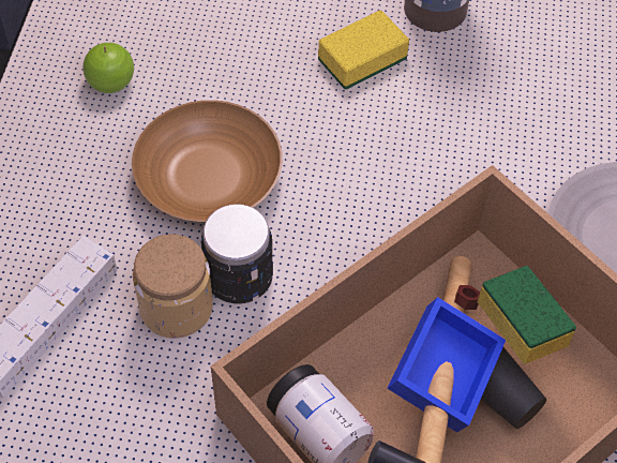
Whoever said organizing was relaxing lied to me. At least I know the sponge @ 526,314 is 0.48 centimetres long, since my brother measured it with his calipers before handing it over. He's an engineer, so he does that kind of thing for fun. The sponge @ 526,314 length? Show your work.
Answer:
0.48 centimetres can't be right, so I'll go by the picture.
Depth: about 120.0 cm
Endpoints: (498, 276), (554, 351)
Span in the image = sqrt((554 - 498)^2 + (351 - 276)^2) = 94 px
Focal length: about 1150 px
Real span = depth * span in the image / focal length = 120.0 * 94 / 1150 = 9.8 cm
